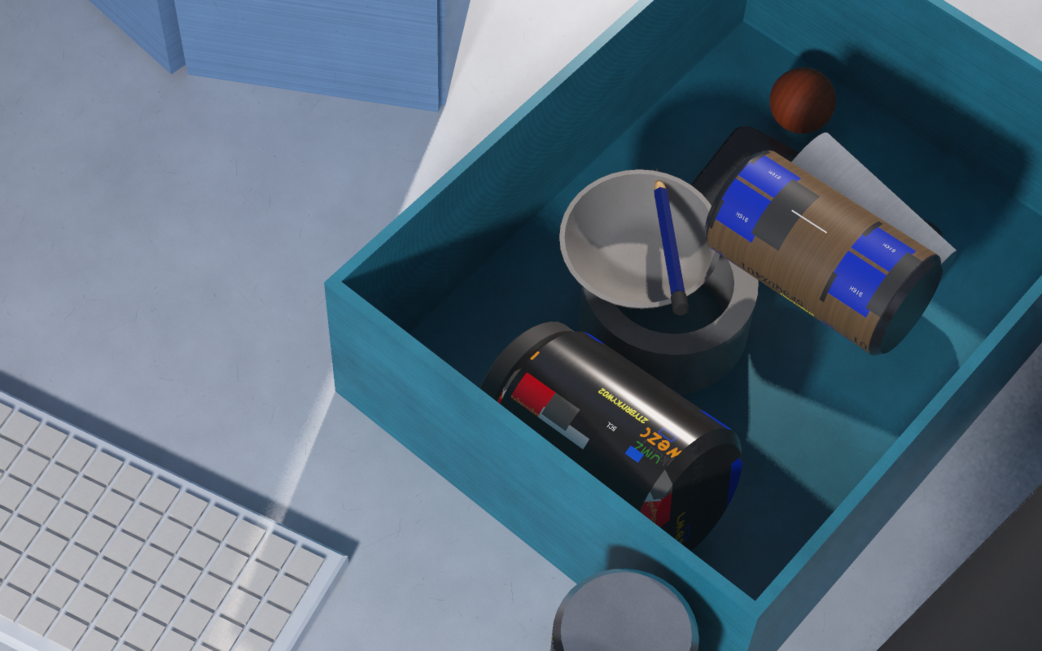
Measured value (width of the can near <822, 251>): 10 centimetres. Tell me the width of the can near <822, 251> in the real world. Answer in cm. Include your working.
Real size: about 10.0 cm (from the question)
There's nothing to calculate: the width is 10.0 cm.
